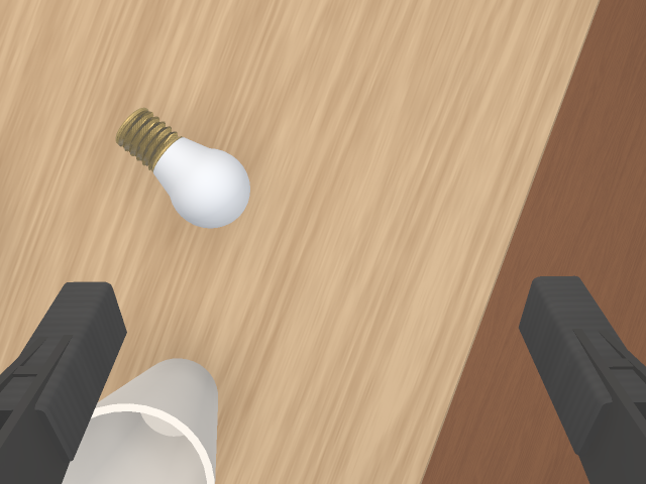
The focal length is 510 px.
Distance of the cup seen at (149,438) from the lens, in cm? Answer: 28.9
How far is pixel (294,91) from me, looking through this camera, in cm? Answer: 30.4
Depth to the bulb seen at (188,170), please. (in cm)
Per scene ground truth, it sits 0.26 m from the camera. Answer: 26
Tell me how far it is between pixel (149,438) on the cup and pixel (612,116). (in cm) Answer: 123.9
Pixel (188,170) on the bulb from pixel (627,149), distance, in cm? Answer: 121.7
